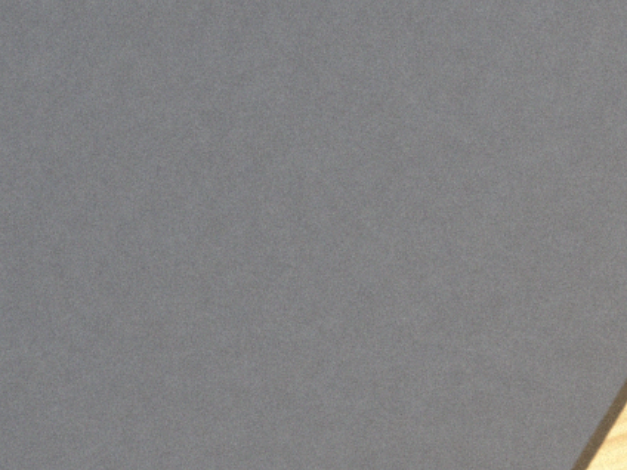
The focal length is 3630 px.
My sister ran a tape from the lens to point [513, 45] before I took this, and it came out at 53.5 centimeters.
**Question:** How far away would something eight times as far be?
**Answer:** 428 centimeters.

